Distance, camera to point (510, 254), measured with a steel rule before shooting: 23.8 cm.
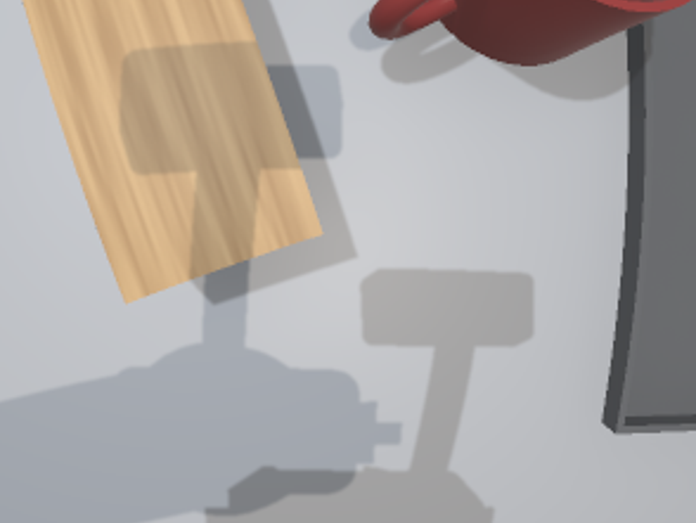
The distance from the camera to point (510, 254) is 23.8 cm.
